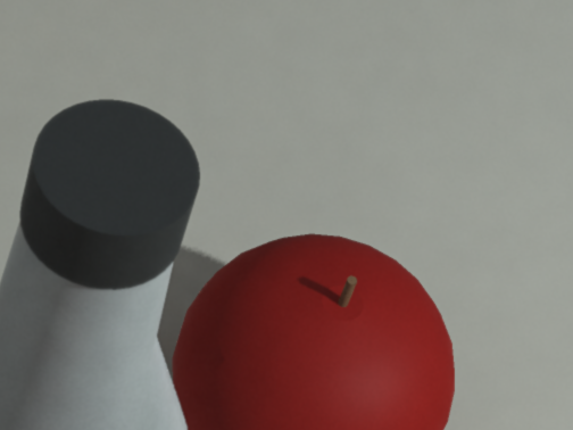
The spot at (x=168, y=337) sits 765 millimetres from the camera.
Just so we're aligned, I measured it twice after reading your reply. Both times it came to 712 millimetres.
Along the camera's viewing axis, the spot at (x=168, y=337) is 712 millimetres out.
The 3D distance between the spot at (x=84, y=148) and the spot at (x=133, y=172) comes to 9 millimetres.
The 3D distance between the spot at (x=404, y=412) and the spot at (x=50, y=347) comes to 178 millimetres.
